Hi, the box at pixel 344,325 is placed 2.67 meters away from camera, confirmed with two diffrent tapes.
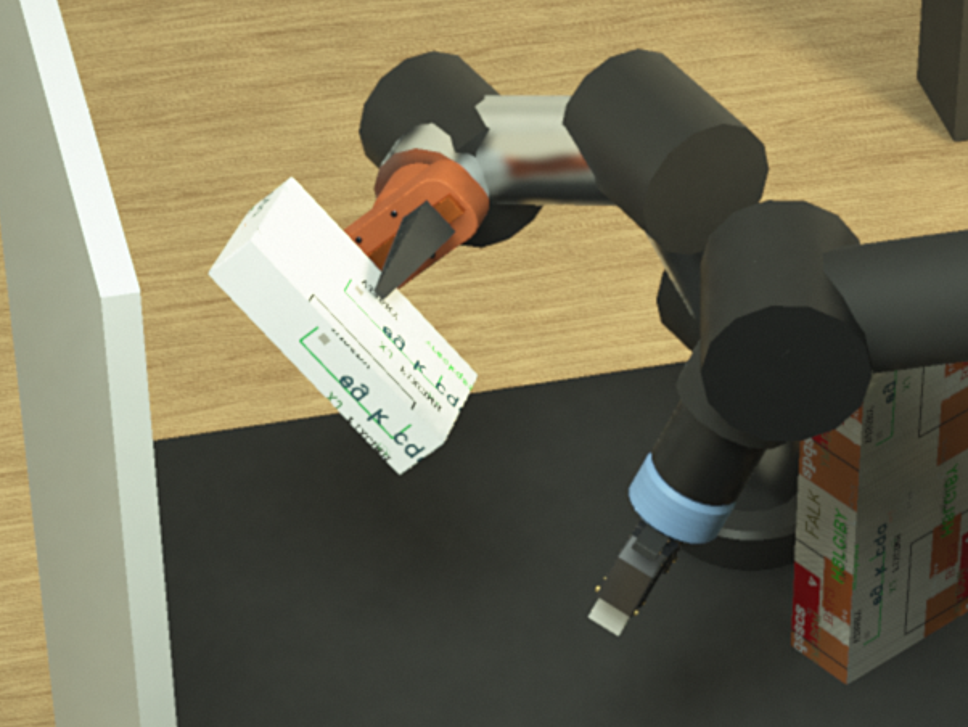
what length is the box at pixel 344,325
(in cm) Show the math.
Distance from the camera = 267.0 cm (from the question)
Edges: (244, 219), (446, 435)
Span in the image = sqrt((446 - 244)^2 + (435 - 219)^2) = 296 px
Focal length: about 3920 px
Physical span = distance from the camera * span in the image / focal length = 267.0 * 296 / 3920 = 20.2 cm
